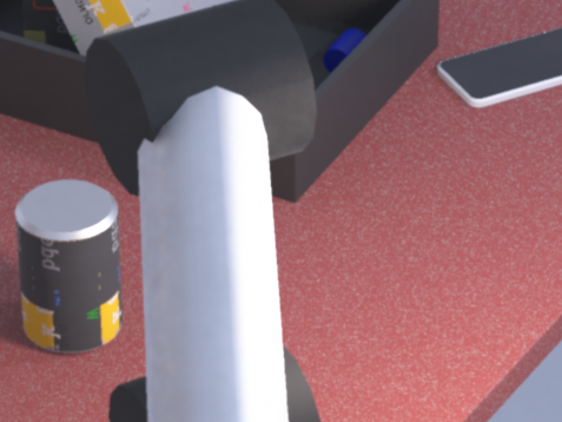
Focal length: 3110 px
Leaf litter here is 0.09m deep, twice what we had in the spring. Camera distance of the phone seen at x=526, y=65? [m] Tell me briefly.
Relative to the camera, the phone seen at x=526, y=65 sits at a depth of 2.59m.
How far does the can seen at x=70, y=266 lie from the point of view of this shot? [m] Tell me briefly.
The depth of the can seen at x=70, y=266 is 2.24m.
